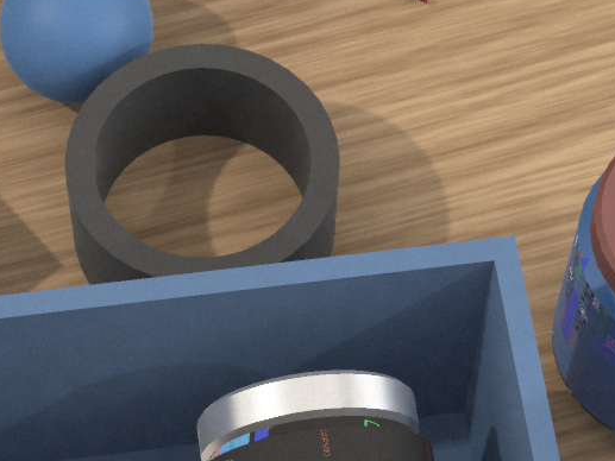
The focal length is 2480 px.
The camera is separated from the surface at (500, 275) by 77 cm.
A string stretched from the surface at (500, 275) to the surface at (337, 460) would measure 8 cm.
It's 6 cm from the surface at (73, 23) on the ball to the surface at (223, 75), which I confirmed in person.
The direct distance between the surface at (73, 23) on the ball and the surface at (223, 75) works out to 6 cm.
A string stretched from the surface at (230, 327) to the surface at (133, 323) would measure 3 cm.
